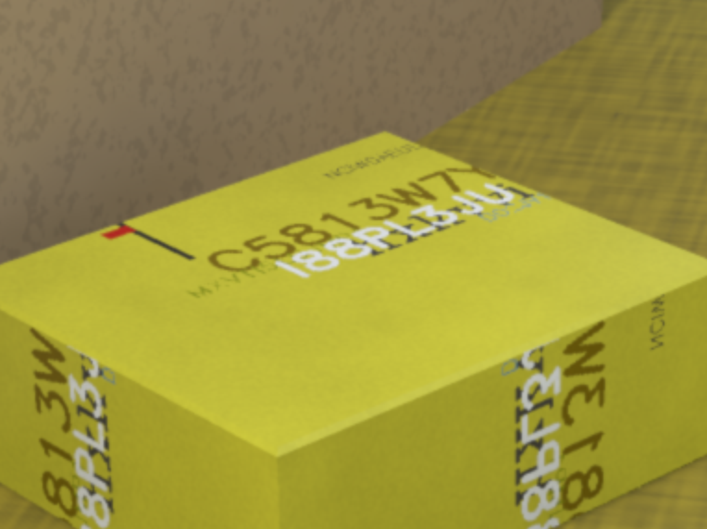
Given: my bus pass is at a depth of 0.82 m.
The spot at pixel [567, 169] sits 0.515 m from the camera.
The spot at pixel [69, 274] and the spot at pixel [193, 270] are 0.017 m apart.
